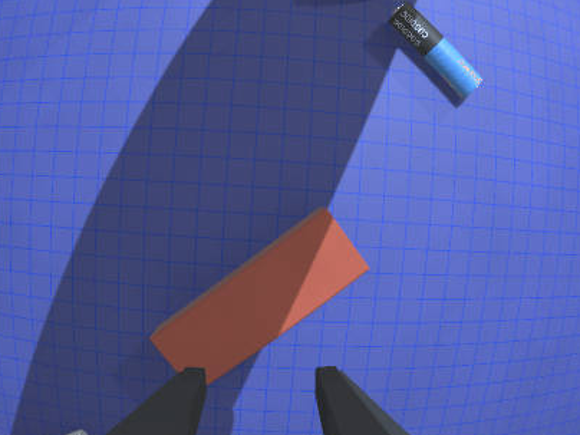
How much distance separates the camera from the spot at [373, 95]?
23.9 cm.
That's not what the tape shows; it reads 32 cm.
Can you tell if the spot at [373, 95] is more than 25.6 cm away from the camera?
Yes.
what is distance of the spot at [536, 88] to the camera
33.3 cm.
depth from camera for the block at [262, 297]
28.6 cm.
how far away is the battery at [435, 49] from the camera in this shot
30 cm.
